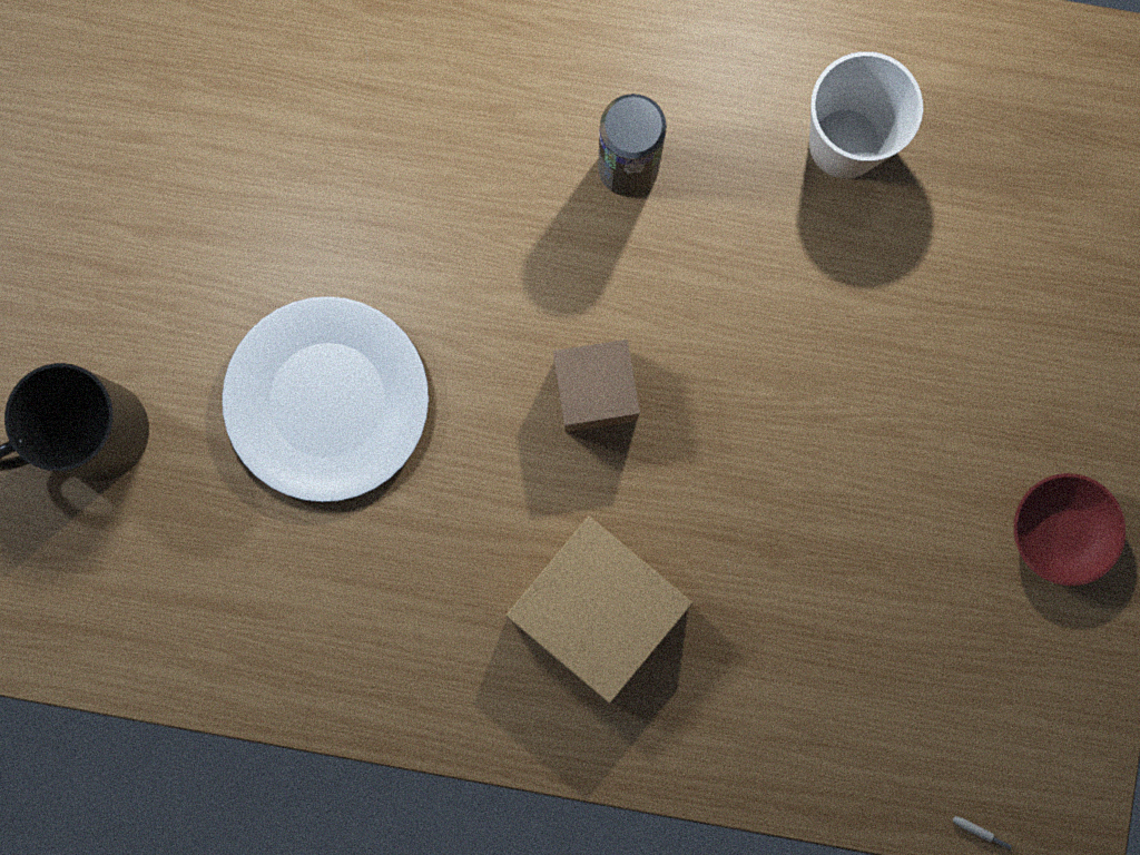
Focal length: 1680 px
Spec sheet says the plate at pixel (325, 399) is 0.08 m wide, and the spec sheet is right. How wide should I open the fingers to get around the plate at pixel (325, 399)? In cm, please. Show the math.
Real size = 8.0 cm (given)
Answer: 8.0 cm
